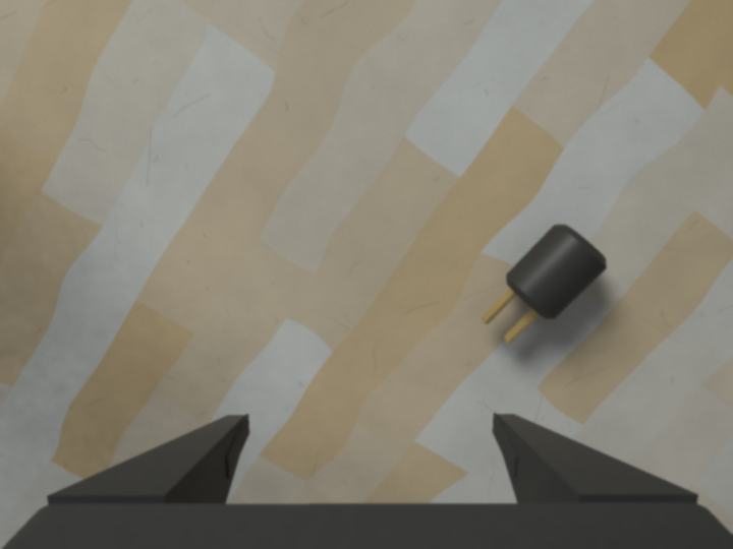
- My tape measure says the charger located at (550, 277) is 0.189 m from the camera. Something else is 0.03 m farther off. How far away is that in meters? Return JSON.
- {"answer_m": 0.219}
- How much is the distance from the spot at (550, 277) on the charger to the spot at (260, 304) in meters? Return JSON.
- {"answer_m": 0.119}
